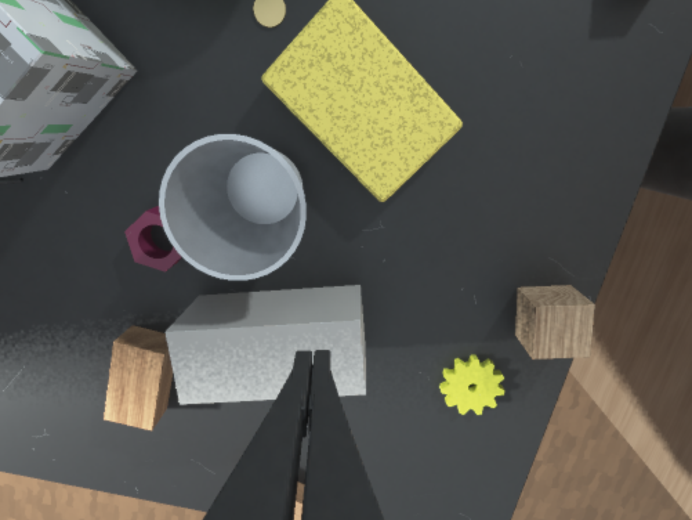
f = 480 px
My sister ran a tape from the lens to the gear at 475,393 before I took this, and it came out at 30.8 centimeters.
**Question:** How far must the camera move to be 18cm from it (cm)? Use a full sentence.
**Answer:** It works out to 12.8cm.

